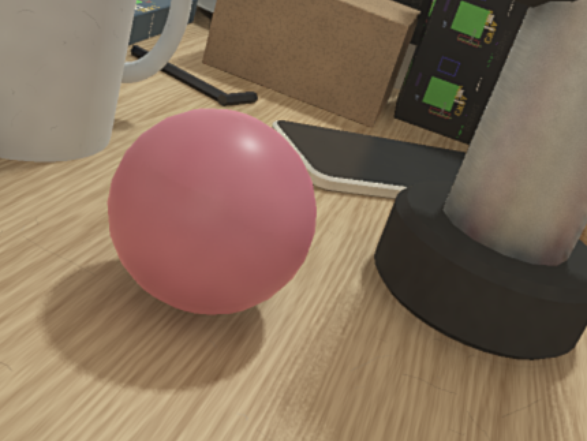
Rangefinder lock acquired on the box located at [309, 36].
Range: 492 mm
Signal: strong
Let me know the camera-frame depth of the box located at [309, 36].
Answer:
492 mm
